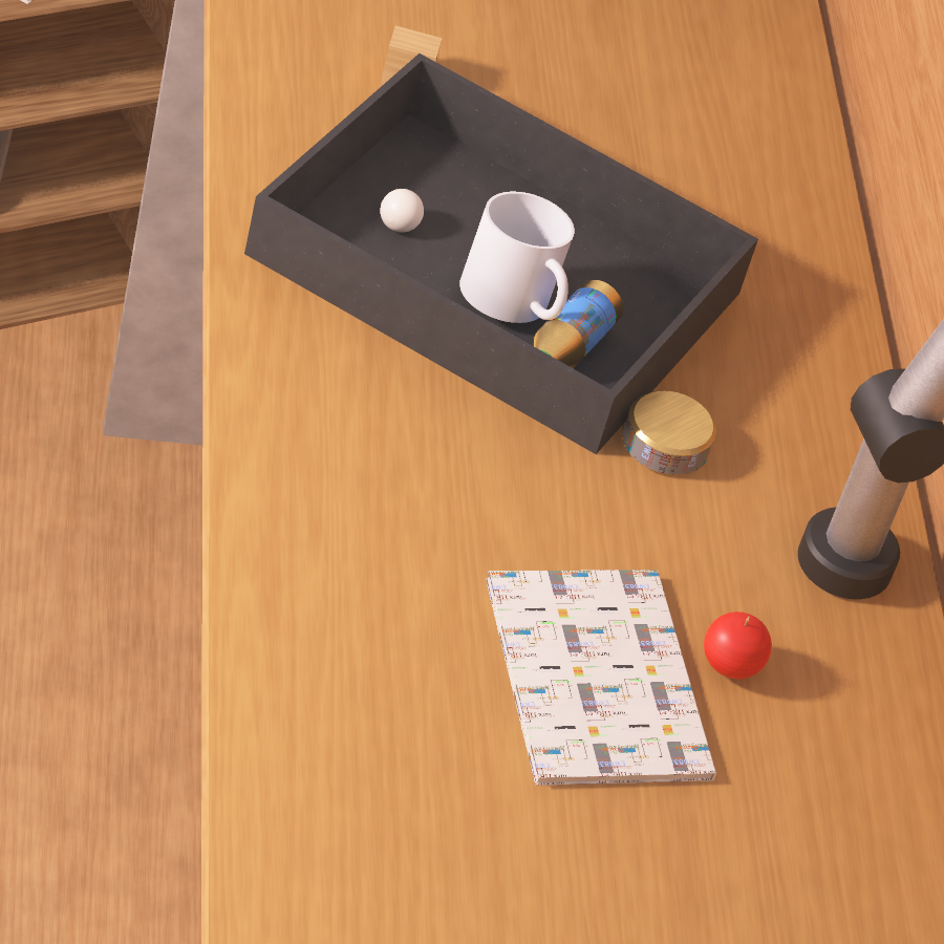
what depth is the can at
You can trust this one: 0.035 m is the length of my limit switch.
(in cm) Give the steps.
Real span ≈ 8.4 cm
Opposite edges: (626, 418), (711, 447)
Span in the image = √((711 − 626)² + (447 − 418)²) = 90 px
Focal length ≈ 3280 px
Distance = focal length × real span / span in the image = 3280 × 8.4 / 90 = 306.1 cm
